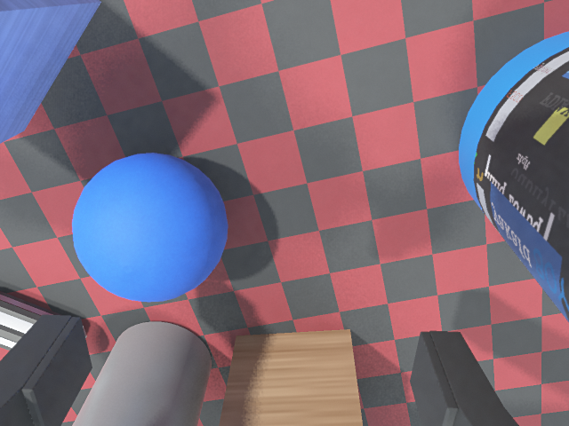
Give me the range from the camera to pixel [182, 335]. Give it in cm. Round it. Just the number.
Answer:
18
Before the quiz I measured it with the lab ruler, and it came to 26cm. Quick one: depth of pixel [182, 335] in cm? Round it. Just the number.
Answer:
26
